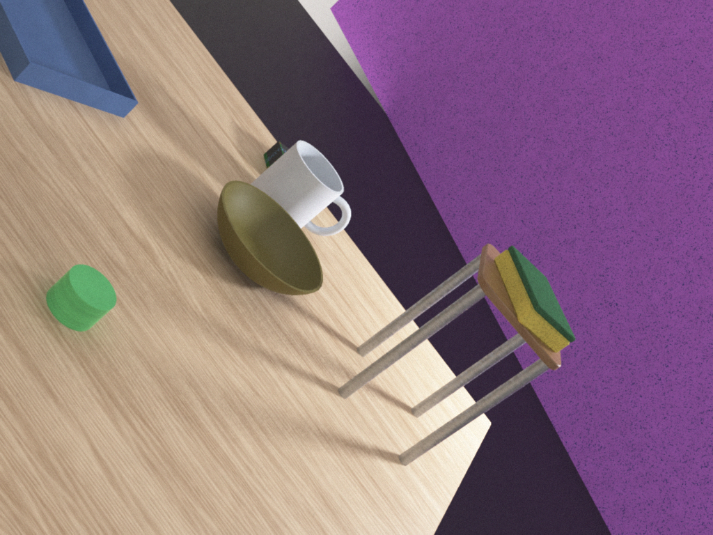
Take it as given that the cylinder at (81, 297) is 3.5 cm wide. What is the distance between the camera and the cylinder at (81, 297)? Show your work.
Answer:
True size = 3.5 cm (from the question)
Opposite edges: (58, 320), (104, 276)
Size in pixels = √((104 - 58)² + (320 - 276)²) = 64 px
Focal length ≈ 860 px
Depth = focal length · true size / size in pixels = 860 · 3.5 / 64 = 47.0 cm
